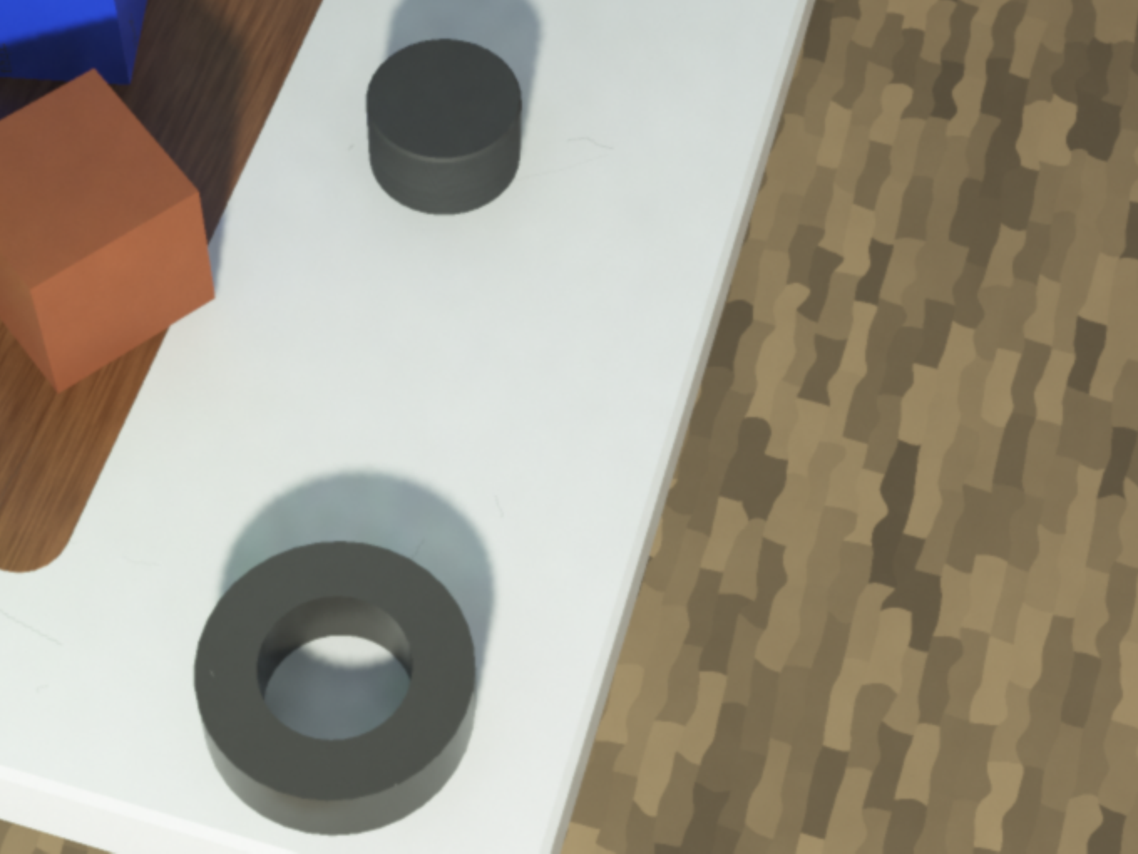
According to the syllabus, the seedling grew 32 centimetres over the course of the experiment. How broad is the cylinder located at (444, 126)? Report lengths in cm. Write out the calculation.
Distance ≈ 58.5 cm
Opposite edges: (367, 127), (521, 127)
Span in pixels = 521 - 367 = 154 px
Focal length ≈ 2500 px
Physical span = distance · span in pixels / focal length = 58.5 · 154 / 2500 = 3.6 cm
